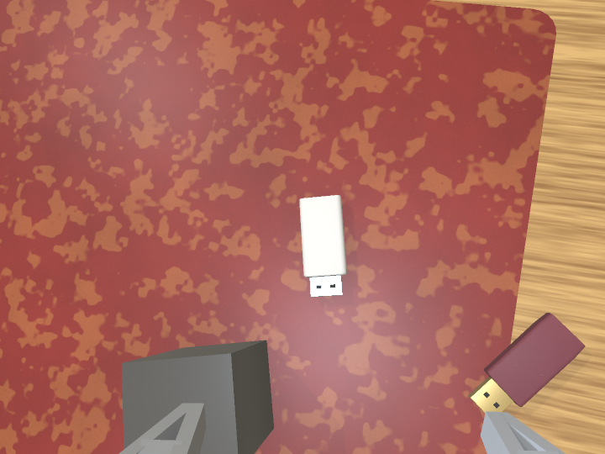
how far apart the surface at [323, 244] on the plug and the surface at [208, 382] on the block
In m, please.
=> 0.077 metres
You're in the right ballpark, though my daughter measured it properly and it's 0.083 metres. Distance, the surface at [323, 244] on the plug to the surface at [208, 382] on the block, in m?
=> 0.083 metres
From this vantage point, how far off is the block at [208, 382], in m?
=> 0.167 metres
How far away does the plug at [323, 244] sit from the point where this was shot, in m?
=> 0.216 metres
